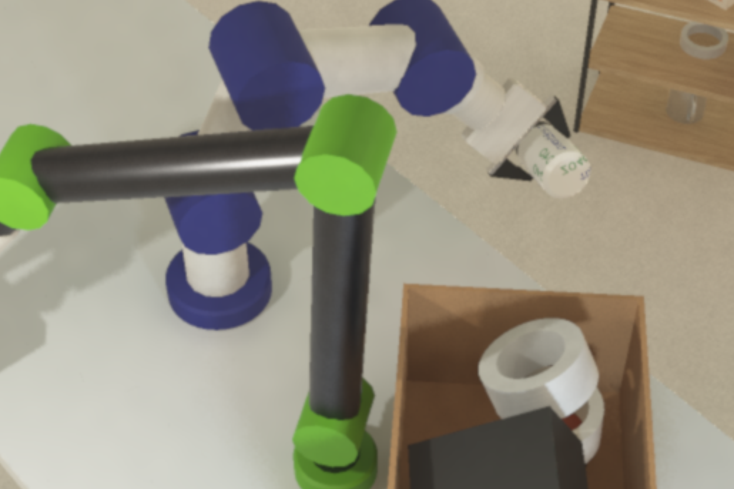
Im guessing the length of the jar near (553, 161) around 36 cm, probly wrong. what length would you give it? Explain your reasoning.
Depth ≈ 182.6 cm
Endpoints: (527, 136), (580, 189)
Size in pixels = √((580 - 527)² + (189 - 136)²) = 75 px
Focal length ≈ 1470 px
True size = depth × size in pixels / focal length = 182.6 × 75 / 1470 = 9.3 cm
